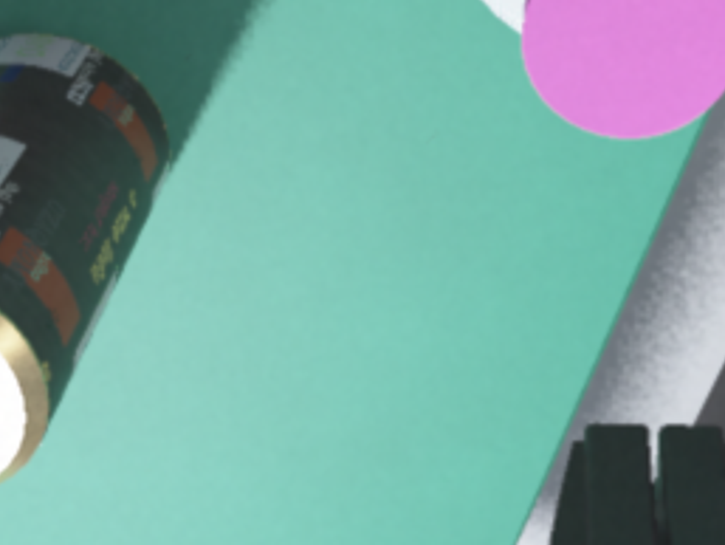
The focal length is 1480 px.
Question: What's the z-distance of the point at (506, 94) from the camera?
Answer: Roughly 41.3 centimeters

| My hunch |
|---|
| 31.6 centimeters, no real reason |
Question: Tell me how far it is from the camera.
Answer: Roughly 41.3 centimeters

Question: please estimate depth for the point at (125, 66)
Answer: Roughly 42.3 centimeters

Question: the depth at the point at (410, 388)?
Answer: Roughly 47.5 centimeters

